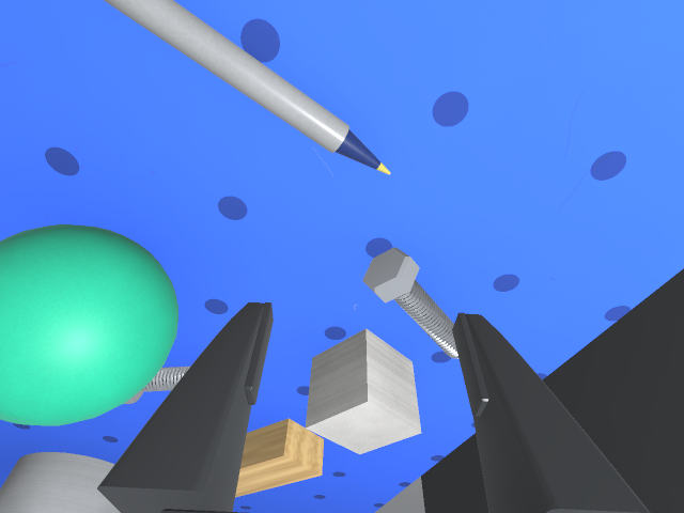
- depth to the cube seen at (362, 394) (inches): 6.3
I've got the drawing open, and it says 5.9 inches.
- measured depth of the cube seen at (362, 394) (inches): 5.9
